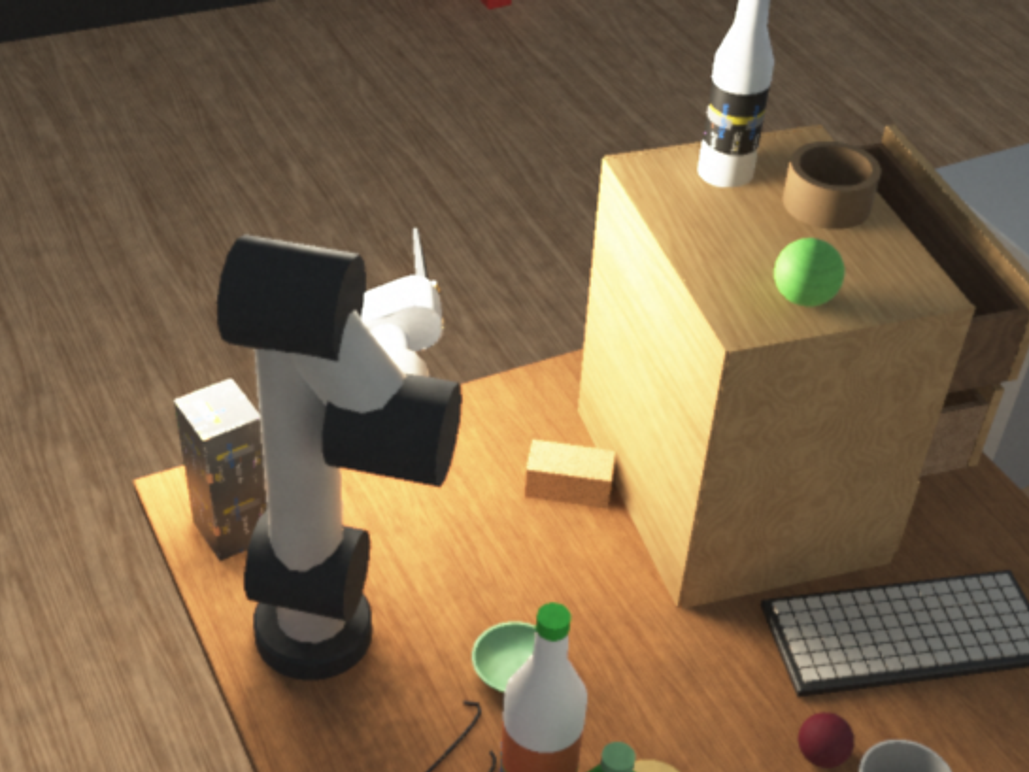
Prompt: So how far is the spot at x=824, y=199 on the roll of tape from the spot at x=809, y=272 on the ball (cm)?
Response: 16

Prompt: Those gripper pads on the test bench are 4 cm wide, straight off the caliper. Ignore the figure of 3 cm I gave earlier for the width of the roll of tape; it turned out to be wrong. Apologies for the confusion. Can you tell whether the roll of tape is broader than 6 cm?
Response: Yes

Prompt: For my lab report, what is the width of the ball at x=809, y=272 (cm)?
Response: 6

